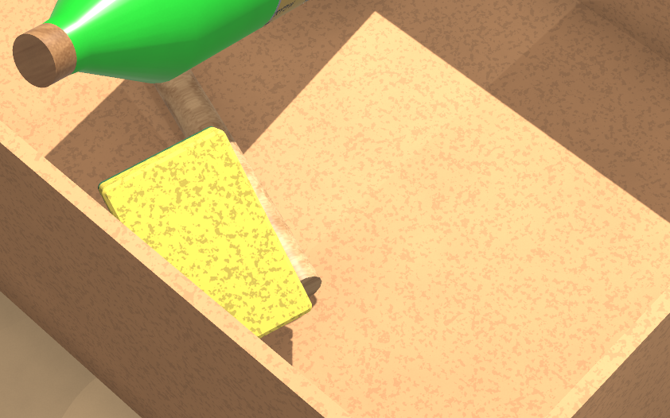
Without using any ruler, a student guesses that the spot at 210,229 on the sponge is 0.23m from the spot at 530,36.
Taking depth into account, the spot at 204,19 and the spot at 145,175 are 0.09m apart.
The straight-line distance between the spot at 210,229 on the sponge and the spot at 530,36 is 0.28m.
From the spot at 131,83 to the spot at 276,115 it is 0.09m.
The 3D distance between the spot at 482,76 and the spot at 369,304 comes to 0.18m.
